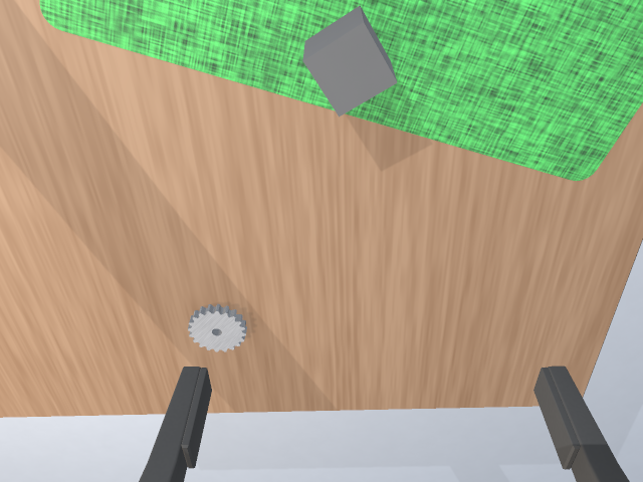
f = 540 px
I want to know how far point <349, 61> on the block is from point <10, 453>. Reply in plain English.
About 243.6 centimeters.
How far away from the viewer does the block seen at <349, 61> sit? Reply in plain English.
Depth: 31.4 centimeters.
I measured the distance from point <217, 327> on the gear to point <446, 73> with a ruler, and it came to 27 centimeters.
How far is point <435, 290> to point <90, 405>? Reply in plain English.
35.3 centimeters
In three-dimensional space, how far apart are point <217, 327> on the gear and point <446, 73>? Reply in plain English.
I get 27 centimeters.
